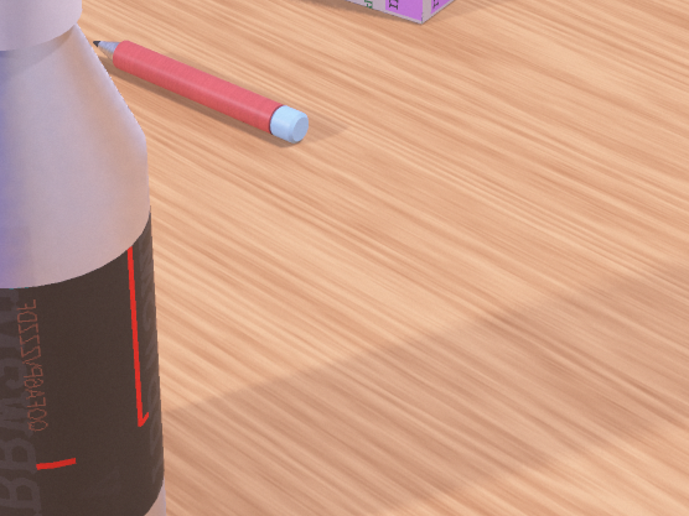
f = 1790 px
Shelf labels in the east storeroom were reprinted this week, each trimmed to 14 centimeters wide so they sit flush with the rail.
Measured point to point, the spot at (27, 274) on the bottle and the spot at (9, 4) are 5 centimeters apart.
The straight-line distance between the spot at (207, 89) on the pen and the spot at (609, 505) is 20 centimeters.
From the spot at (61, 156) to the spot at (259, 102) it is 22 centimeters.
